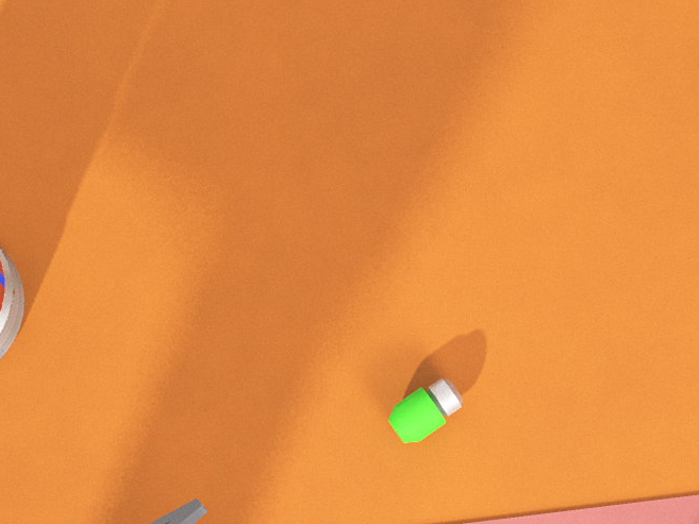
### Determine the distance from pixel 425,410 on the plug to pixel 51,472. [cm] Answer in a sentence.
The 3D distance between pixel 425,410 on the plug and pixel 51,472 comes to 20 centimetres.

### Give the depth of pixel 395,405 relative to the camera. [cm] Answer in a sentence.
Pixel 395,405 is at a depth of 111.6 centimetres.

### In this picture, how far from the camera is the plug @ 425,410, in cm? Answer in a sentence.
The range from the camera to the plug @ 425,410 is 110.6 centimetres.

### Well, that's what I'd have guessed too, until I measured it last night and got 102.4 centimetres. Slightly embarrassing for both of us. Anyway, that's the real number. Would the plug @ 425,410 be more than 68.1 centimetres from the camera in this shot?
Yes.

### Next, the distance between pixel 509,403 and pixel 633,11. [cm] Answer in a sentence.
Between pixel 509,403 and pixel 633,11, the distance is 21.2 centimetres.

